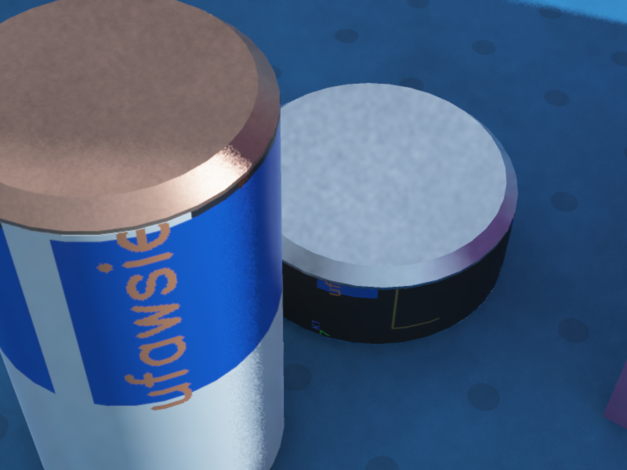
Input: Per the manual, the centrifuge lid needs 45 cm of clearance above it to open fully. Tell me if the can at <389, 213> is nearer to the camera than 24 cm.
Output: no
